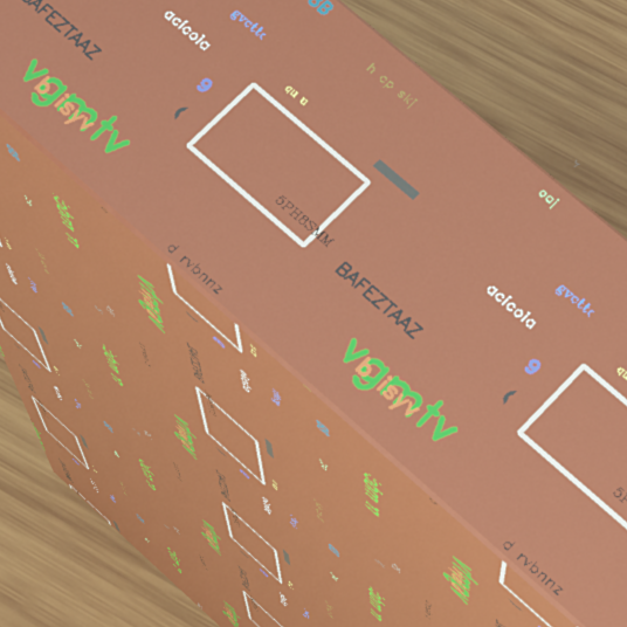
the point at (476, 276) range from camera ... 431 mm
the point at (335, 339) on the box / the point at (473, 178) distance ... 40 mm
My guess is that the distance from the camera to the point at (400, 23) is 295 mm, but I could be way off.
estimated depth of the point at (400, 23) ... 801 mm
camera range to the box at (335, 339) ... 427 mm
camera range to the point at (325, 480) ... 469 mm
